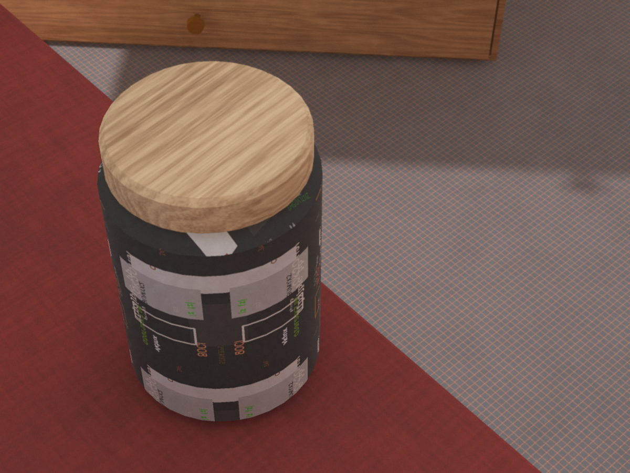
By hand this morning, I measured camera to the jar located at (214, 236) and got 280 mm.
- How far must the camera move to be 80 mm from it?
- That comes to 200 mm.
